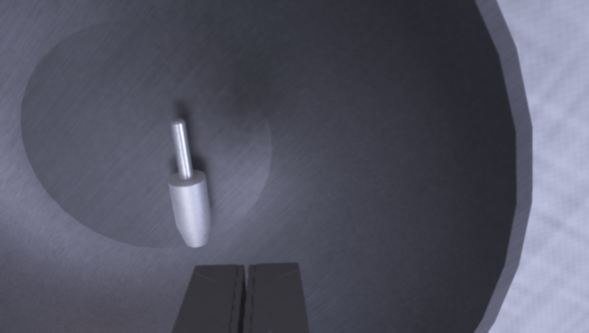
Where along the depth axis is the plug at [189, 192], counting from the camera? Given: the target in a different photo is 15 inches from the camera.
5.6 inches
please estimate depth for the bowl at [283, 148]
5.8 inches
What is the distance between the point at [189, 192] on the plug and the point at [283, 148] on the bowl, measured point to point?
1.2 inches
